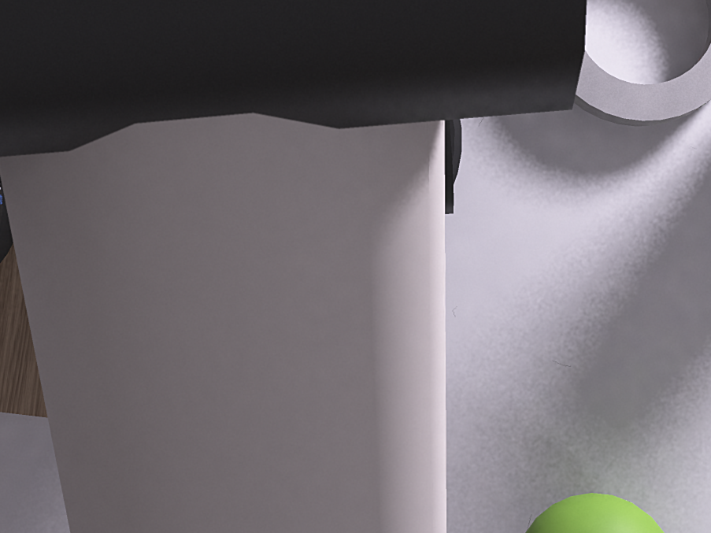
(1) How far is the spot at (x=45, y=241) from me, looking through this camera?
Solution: The spot at (x=45, y=241) sits about 273 mm away.
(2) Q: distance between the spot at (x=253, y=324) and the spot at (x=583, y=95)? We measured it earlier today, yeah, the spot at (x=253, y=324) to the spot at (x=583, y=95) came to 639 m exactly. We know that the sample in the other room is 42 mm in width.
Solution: I think there's been a mix-up: it looks like 639 mm, not 639 m.
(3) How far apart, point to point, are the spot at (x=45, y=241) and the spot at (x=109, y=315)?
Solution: Just about 16 mm.
